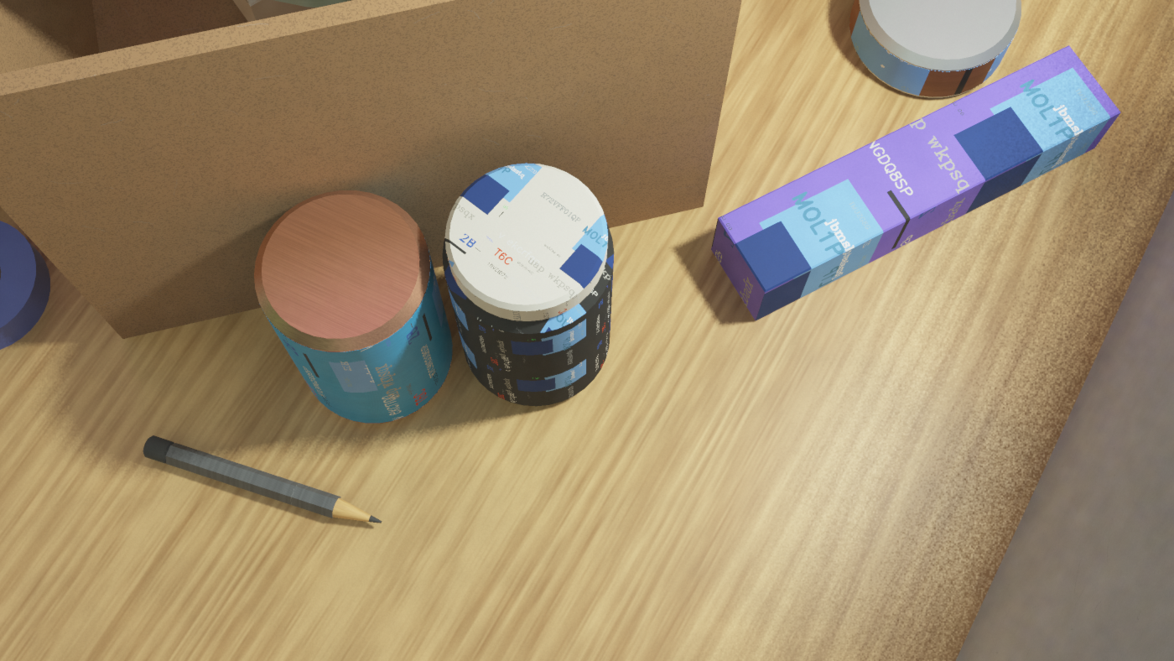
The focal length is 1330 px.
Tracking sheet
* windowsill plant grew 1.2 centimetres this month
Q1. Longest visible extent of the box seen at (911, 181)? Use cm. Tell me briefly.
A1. Around 21.1 centimetres long.

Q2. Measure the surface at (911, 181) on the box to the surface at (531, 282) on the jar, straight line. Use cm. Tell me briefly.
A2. Roughly 22 centimetres.

